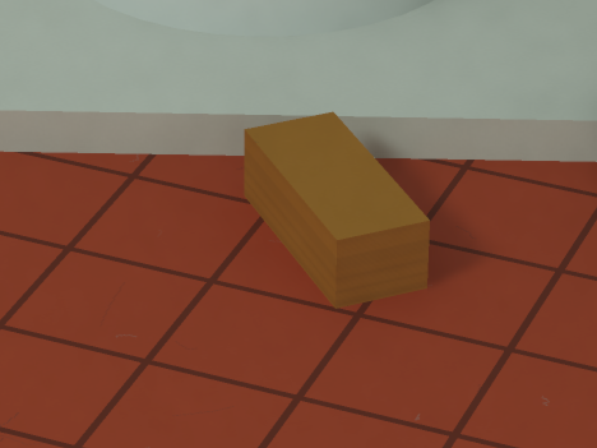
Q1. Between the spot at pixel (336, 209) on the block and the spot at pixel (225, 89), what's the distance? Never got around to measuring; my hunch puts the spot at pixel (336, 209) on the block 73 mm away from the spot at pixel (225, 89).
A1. about 63 mm

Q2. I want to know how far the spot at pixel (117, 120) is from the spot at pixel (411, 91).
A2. about 63 mm

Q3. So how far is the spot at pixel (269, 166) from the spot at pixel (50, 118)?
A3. about 55 mm

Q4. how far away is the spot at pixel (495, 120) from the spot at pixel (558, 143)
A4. about 14 mm

